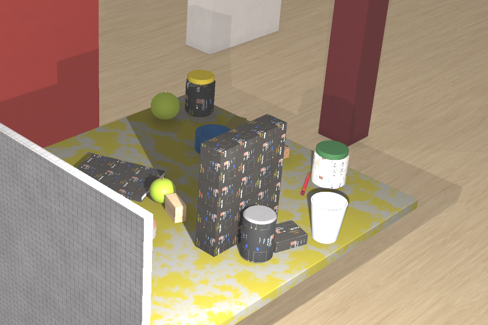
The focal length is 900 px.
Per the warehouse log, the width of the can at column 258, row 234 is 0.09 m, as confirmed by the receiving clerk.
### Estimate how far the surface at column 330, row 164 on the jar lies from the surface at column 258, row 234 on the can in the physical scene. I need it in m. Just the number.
0.49

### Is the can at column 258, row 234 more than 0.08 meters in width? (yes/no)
yes

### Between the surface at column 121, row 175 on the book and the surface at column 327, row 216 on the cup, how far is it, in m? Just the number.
0.69

